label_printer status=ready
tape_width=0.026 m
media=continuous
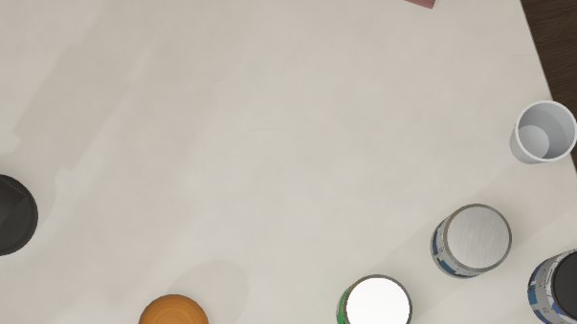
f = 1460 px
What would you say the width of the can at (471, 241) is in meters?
0.07 m
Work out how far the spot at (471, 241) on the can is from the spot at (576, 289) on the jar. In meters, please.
0.12 m
